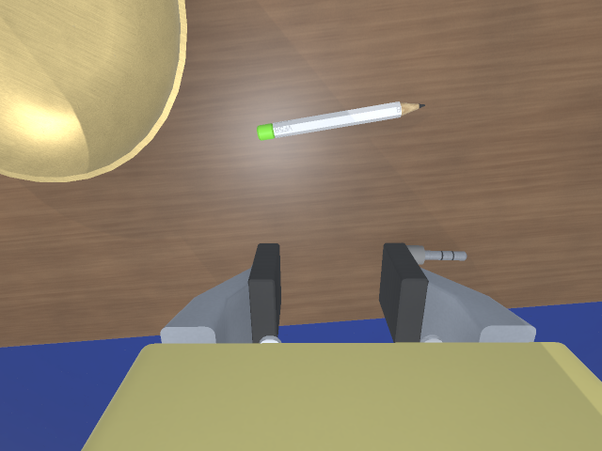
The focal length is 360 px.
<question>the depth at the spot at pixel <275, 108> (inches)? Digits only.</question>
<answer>8.6</answer>
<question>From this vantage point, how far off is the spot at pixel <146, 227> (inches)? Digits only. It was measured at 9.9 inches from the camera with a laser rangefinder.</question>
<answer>9.9</answer>
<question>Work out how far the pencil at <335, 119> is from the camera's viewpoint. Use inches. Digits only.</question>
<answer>8.3</answer>
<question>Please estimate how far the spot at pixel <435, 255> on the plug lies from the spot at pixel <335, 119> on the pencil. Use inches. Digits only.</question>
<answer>4.5</answer>
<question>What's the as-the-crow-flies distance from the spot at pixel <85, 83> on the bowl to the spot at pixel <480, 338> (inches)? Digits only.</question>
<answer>9.2</answer>
